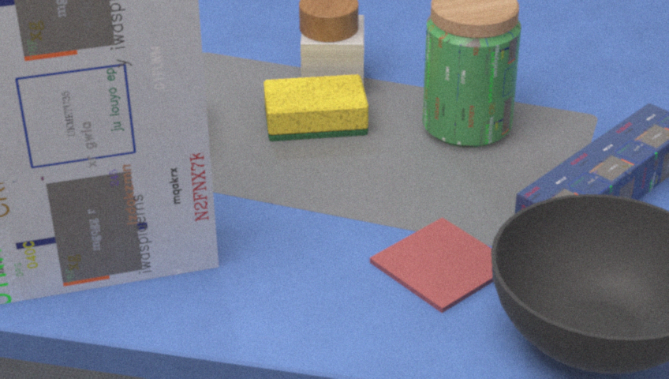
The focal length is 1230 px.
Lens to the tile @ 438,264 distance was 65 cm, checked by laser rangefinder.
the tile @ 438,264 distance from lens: 65 cm.
